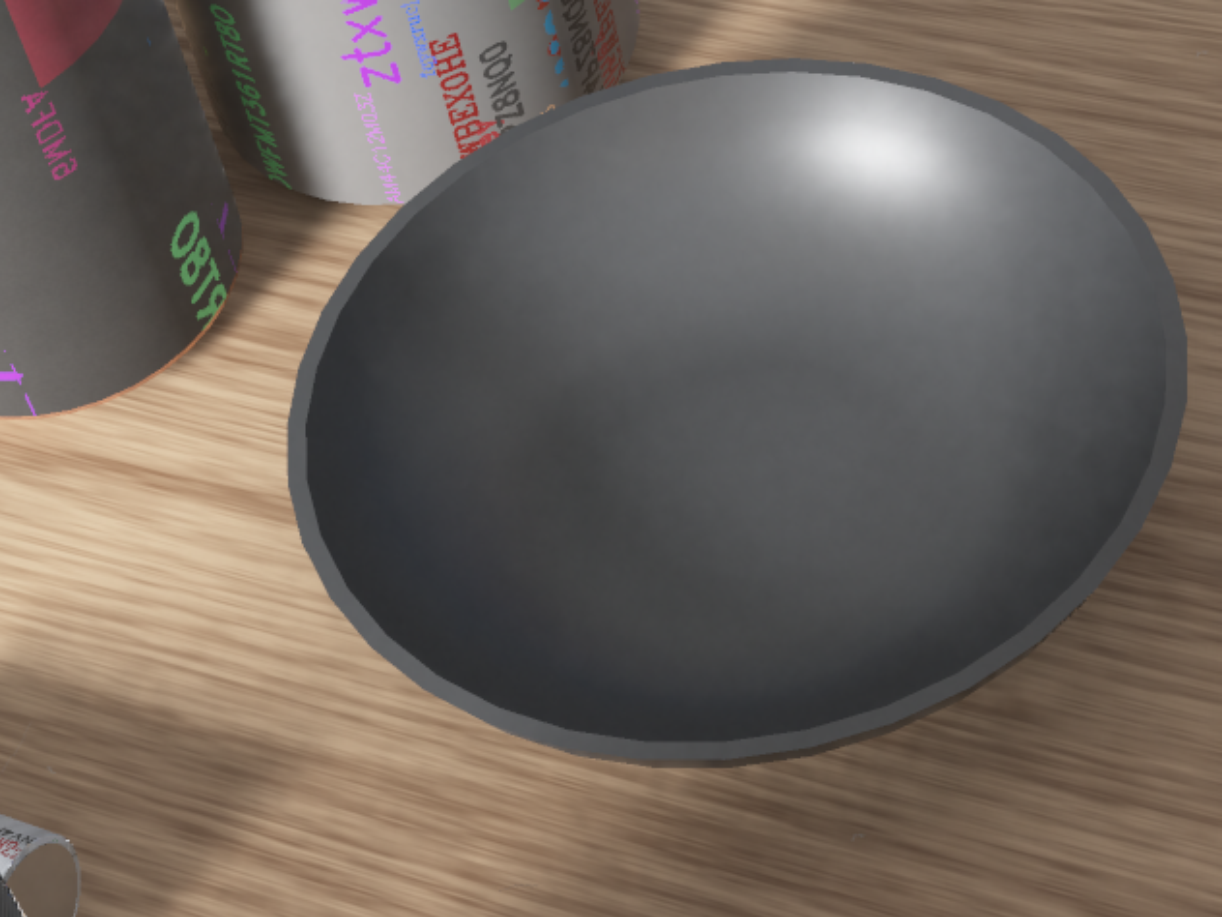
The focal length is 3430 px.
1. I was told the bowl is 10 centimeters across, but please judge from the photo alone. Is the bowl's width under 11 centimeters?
No.
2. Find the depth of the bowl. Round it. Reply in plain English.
Somewhere near 54 centimeters.
